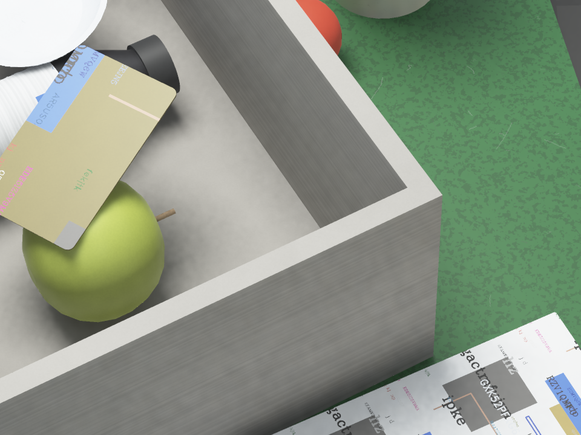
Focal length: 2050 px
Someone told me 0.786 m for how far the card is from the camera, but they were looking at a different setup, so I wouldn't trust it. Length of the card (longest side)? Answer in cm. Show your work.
Distance from the camera ~ 88.9 cm
Edge pixels: (20, 226), (128, 66)
Size in the image = sqrt((128 - 20)**2 + (226 - 66)**2) = 193 px
True size = distance from the camera * size in the image / focal length = 88.9 * 193 / 2050 = 8.4 cm
